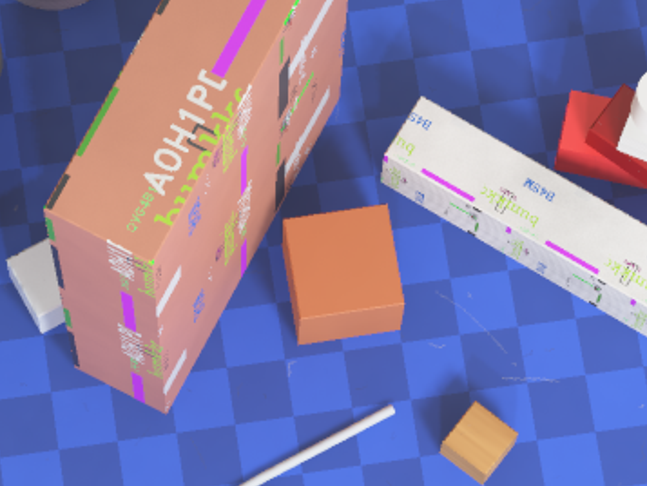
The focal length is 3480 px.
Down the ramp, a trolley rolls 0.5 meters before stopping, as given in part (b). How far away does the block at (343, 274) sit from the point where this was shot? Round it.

1.7 meters.

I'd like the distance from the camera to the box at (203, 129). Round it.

1.5 meters.

